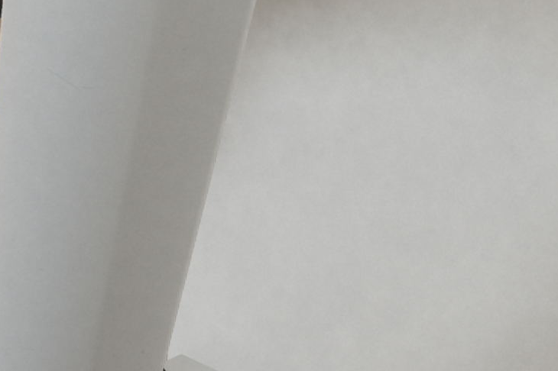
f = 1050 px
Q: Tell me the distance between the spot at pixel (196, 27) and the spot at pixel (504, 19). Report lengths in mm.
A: 305 millimetres.
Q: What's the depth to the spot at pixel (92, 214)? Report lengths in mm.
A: 244 millimetres.
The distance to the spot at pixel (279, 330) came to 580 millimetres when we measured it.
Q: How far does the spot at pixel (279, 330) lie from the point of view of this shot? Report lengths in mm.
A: 580 millimetres.
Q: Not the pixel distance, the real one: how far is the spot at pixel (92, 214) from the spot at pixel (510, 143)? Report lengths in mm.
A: 282 millimetres.
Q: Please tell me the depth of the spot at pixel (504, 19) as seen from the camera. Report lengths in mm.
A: 459 millimetres.
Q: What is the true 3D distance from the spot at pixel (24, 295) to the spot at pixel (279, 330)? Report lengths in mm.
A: 343 millimetres.
